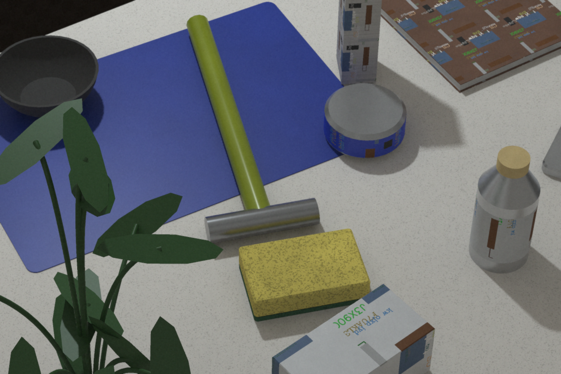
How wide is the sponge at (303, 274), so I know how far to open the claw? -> Around 0.08 m.
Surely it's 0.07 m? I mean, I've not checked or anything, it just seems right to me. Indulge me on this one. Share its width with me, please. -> Around 0.08 m.
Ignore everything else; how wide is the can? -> Around 0.08 m.
